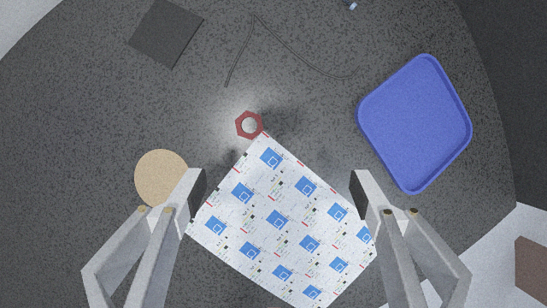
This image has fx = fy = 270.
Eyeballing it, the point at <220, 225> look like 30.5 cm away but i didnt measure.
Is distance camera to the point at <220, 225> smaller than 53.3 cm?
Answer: Yes.
